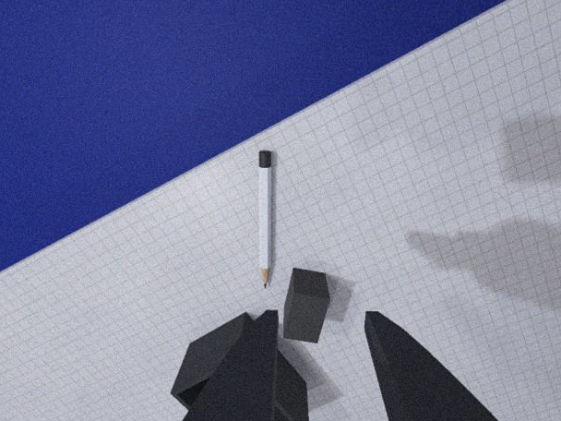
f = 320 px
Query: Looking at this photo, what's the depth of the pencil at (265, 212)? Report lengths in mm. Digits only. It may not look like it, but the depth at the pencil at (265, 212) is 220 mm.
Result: 220
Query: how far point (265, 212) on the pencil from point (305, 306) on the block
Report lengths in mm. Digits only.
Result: 68
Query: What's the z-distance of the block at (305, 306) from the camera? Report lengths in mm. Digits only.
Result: 215
